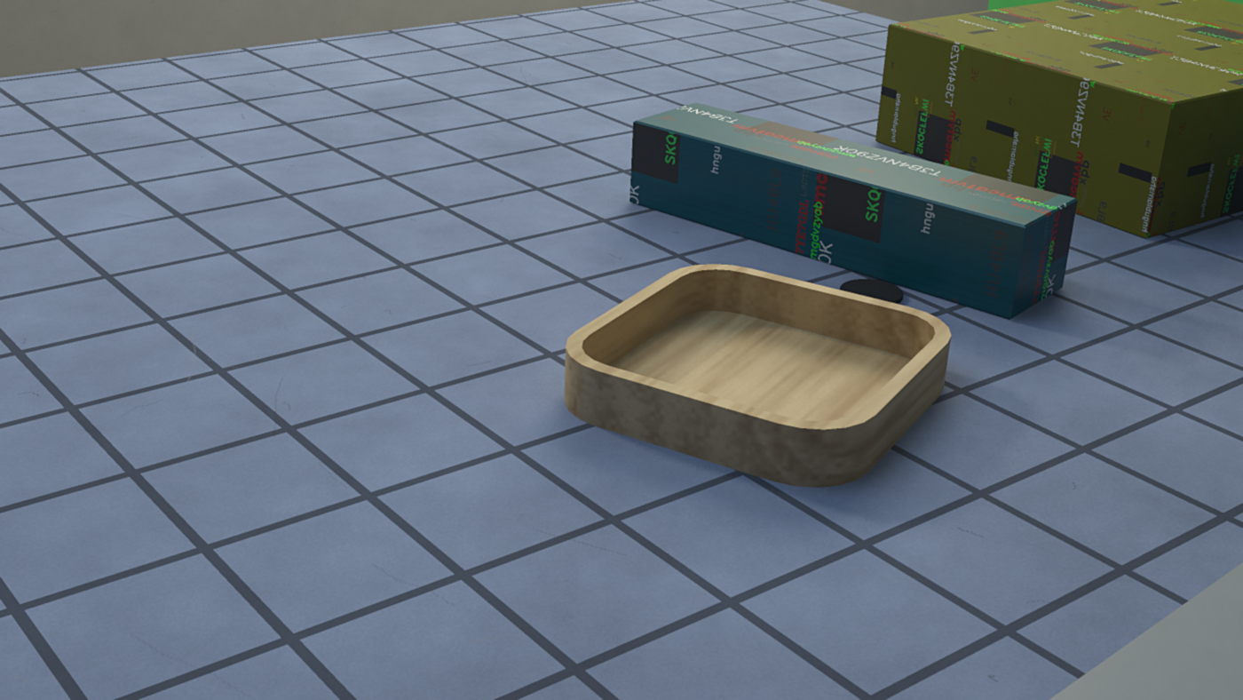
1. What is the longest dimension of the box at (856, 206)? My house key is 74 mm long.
191 mm
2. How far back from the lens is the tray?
515 mm
